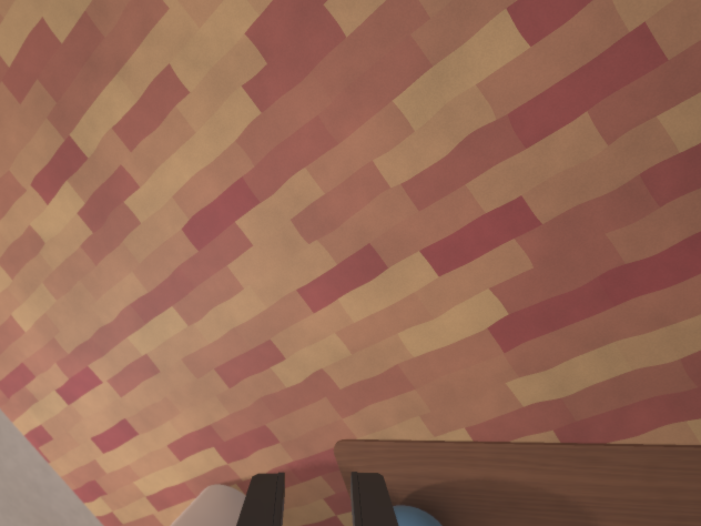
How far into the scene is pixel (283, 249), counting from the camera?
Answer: 29.1 cm
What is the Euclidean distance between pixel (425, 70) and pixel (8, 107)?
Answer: 27 cm
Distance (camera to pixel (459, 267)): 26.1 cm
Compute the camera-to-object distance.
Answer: 26.1 cm
